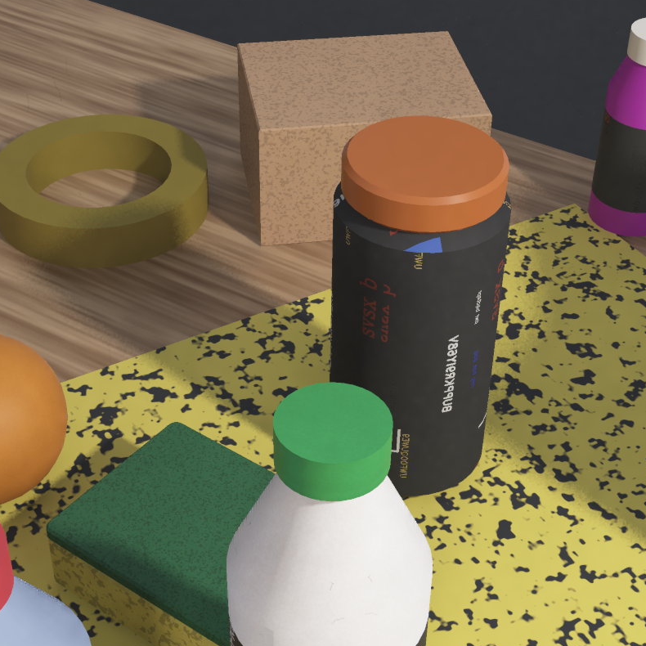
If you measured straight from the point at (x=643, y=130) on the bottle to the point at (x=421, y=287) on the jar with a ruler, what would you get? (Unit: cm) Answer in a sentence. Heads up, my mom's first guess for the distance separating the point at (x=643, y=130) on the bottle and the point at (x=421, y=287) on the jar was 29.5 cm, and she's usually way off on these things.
The straight-line distance between the point at (x=643, y=130) on the bottle and the point at (x=421, y=287) on the jar is 23.9 centimeters.
